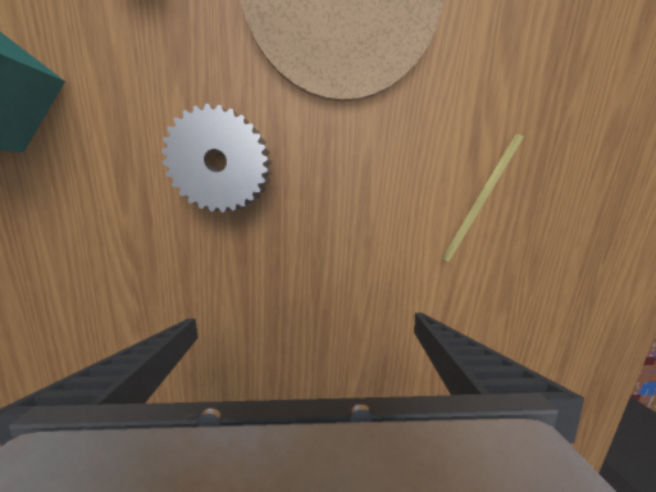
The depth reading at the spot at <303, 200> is 14.3 cm.
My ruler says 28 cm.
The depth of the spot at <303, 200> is 28 cm.
